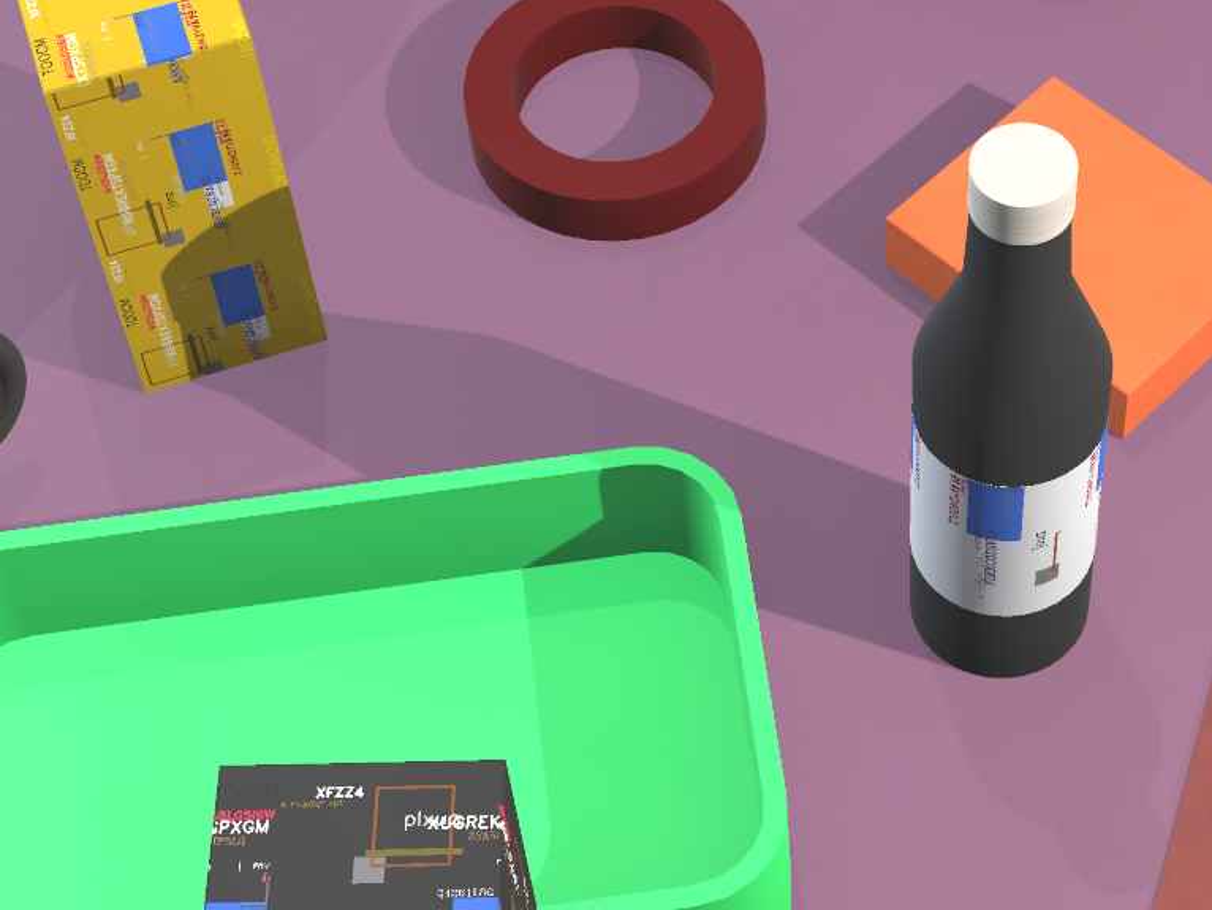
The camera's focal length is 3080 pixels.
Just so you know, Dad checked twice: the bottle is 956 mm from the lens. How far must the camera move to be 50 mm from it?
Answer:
That would be 906 mm.
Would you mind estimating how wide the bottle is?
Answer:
62 mm
